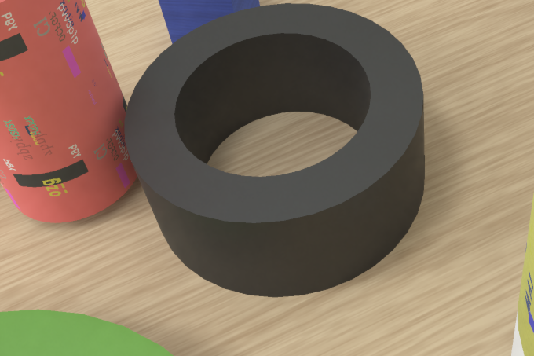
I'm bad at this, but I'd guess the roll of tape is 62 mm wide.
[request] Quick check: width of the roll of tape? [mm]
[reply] I'd put it at 109 mm.
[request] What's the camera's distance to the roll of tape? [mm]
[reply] Roughly 264 mm.
